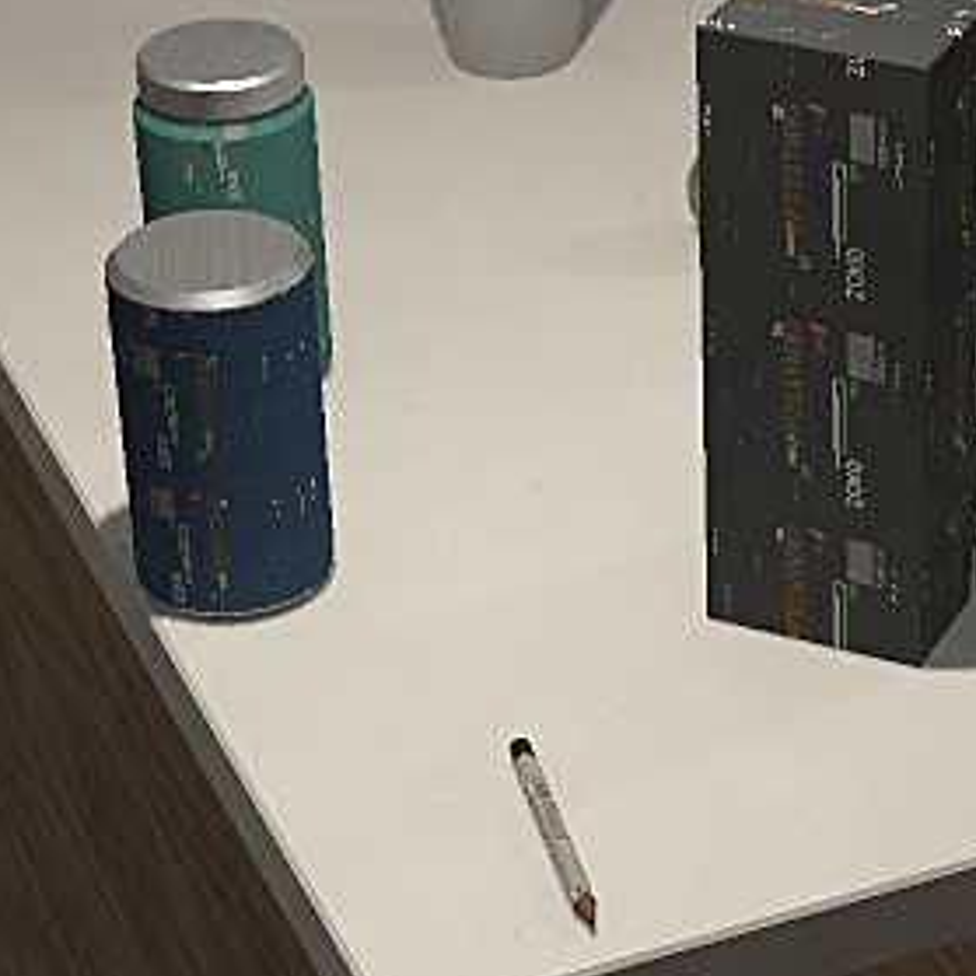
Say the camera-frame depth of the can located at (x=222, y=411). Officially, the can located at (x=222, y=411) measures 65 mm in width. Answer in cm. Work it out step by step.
Actual span ≈ 6.5 cm (from the question)
Edges: (119, 422), (322, 406)
Span in pixels = √((322 − 119)² + (422 − 406)²) = 204 px
Focal length ≈ 3870 px
Distance from the camera = focal length × actual span / span in pixels = 3870 × 6.5 / 204 = 123.3 cm
